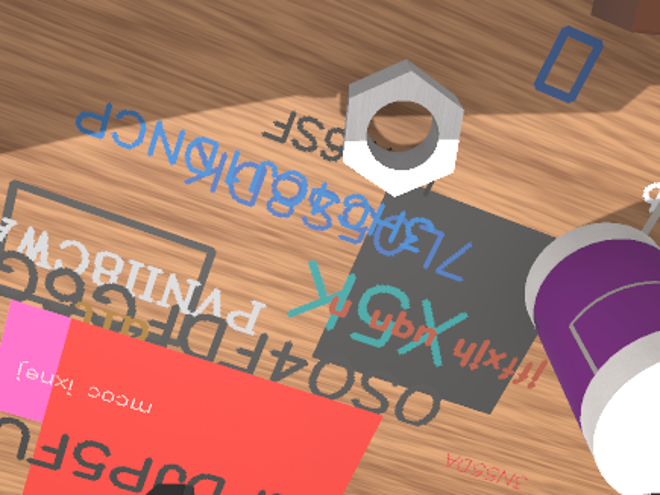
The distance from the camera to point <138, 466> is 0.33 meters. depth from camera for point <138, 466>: Along the camera's viewing axis, point <138, 466> is 0.33 meters out.
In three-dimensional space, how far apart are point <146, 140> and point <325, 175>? Point <146, 140> and point <325, 175> are 0.068 meters apart.
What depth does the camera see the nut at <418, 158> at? The depth of the nut at <418, 158> is 0.247 meters.
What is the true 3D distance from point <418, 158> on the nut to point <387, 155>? Taking depth into account, point <418, 158> on the nut and point <387, 155> are 0.012 meters apart.
